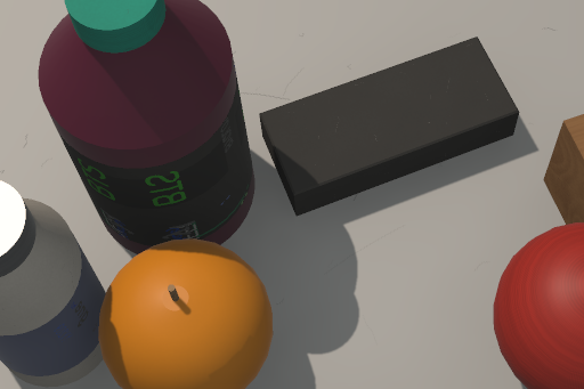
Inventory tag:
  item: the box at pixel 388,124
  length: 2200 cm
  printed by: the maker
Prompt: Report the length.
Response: Roughly 10.3 cm. The 2200 cm figure must have the wrong number or unit.

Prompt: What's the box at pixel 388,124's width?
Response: 4.5 cm

